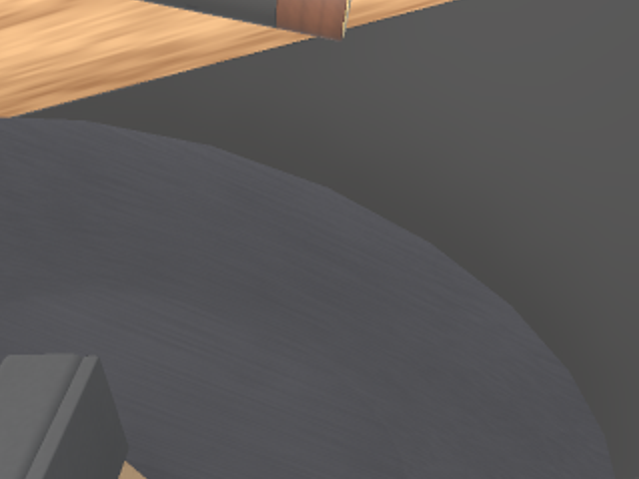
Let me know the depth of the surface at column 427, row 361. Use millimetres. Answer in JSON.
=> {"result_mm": 167}
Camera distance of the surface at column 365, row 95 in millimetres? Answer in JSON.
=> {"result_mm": 143}
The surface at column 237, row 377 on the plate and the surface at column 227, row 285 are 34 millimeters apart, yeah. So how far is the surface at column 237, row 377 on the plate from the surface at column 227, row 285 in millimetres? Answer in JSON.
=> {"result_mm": 34}
